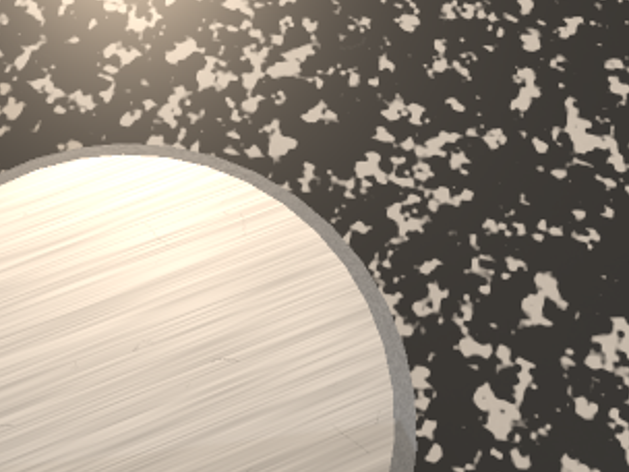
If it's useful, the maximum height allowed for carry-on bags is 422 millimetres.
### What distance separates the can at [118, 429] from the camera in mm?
136

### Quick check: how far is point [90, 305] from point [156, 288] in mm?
10

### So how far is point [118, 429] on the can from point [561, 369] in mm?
86

